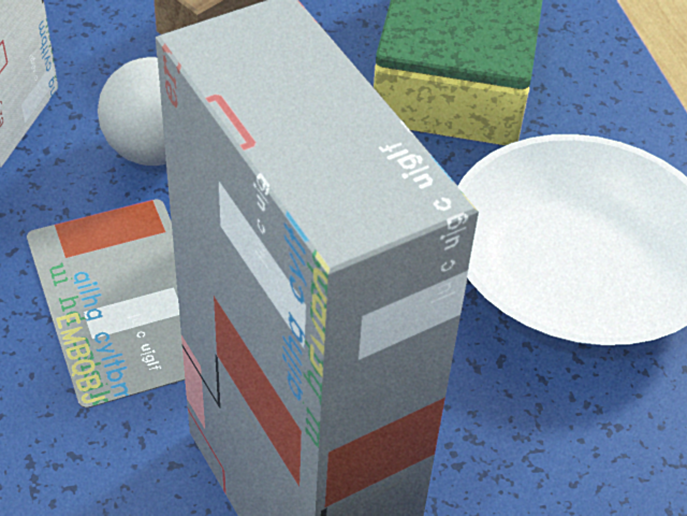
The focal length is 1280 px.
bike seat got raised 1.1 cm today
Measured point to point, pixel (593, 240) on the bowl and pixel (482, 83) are 7.6 cm apart.
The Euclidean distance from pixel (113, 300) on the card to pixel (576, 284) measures 17.2 cm.
